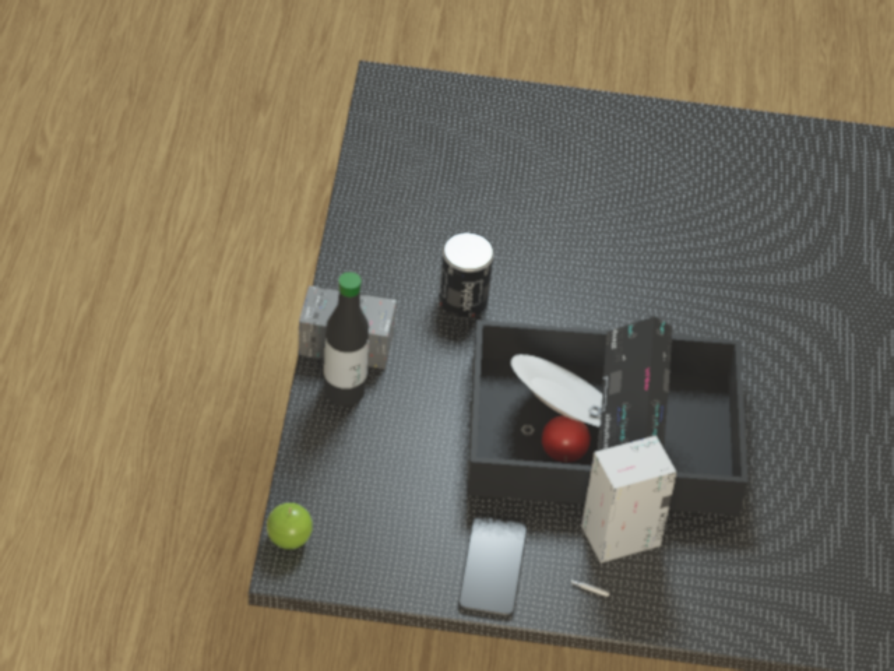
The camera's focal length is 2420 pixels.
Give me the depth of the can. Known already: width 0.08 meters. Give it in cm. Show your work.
Physical span ~ 8.0 cm (given)
Edge pixels: (440, 274), (489, 278)
Span in the image = sqrt((489 - 440)**2 + (278 - 274)**2) = 49 px
Distance from the camera = focal length * physical span / span in the image = 2420 * 8.0 / 49 = 395.1 cm
